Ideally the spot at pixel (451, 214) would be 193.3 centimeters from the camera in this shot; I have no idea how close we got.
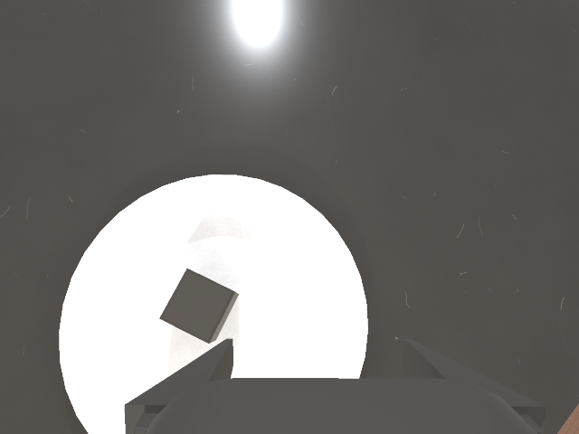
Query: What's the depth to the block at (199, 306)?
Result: 20.2 centimeters.
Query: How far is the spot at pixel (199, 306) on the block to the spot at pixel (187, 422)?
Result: 14.1 centimeters
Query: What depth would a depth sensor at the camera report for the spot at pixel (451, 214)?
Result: Roughly 26.2 centimeters from the viewpoint.
